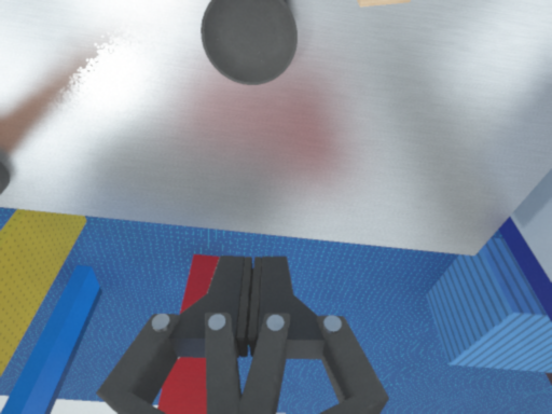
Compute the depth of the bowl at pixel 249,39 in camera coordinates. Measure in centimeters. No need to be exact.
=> 33cm
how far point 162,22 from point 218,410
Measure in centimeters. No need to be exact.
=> 34cm
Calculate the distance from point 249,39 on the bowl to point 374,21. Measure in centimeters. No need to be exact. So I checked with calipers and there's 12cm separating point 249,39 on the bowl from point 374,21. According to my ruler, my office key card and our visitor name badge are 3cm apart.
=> 12cm
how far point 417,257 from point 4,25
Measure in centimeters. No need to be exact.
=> 205cm
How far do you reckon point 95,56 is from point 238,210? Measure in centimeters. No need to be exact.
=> 26cm
